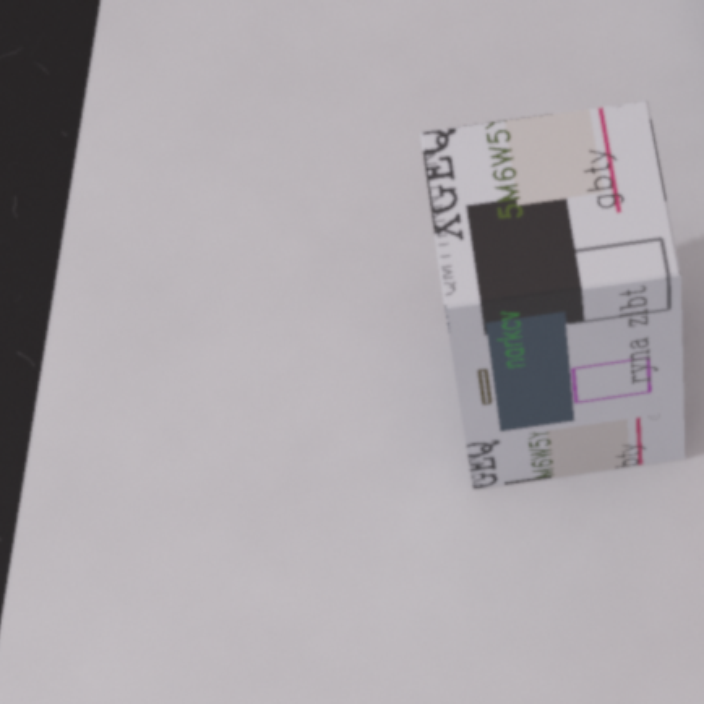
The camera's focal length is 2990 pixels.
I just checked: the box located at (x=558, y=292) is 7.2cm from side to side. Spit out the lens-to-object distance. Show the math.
Physical span = 7.2 cm (as stated)
Edge pixels: (445, 310), (679, 277)
Span in pixels = sqrt((679 - 445)**2 + (310 - 277)**2) = 236 px
Distance from the camera = focal length * physical span / span in pixels = 2990 * 7.2 / 236 = 91.2 cm
